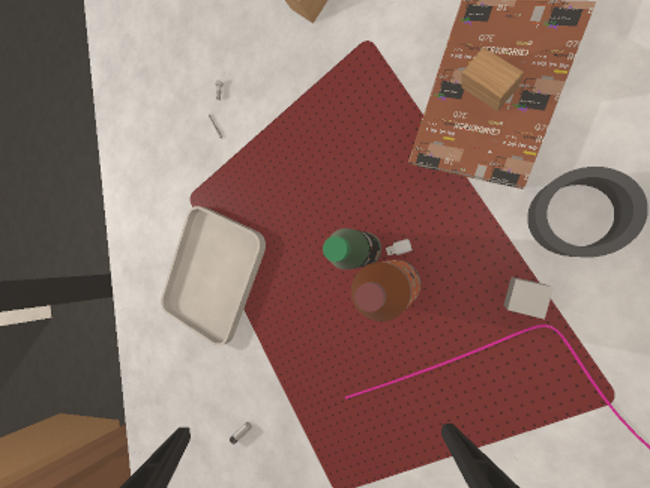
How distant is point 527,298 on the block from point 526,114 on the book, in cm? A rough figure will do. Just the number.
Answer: 22
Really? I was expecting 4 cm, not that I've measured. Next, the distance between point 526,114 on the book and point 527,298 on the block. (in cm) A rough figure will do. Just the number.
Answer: 22
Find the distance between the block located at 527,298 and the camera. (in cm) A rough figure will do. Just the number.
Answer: 41
